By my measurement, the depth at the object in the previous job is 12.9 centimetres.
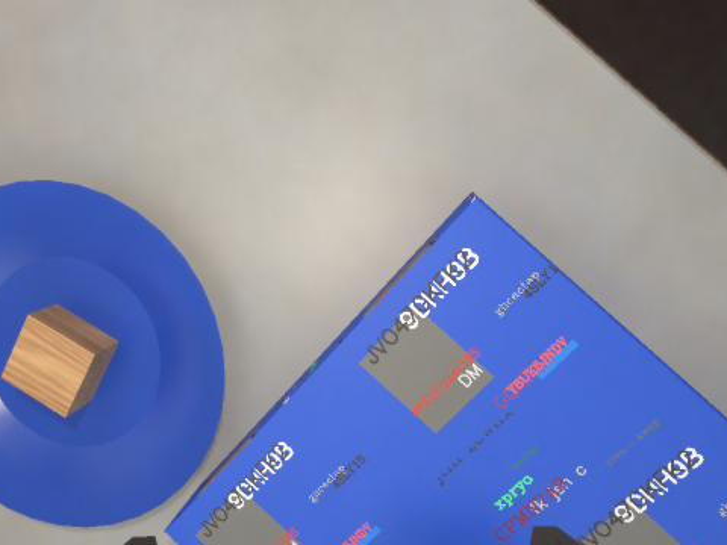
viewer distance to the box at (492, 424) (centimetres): 26.2
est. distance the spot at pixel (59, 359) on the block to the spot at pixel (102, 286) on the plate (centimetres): 4.2
